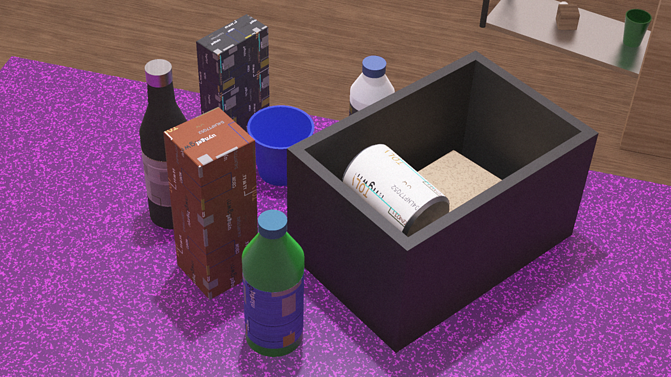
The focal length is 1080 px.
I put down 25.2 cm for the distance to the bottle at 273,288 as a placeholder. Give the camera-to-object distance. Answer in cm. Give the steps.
True size ≈ 6.5 cm
Edge pixels: (242, 283), (303, 283)
Size in the image = 303 - 242 = 61 px
Depth = focal length · true size / size in the image = 1080 · 6.5 / 61 = 115.1 cm
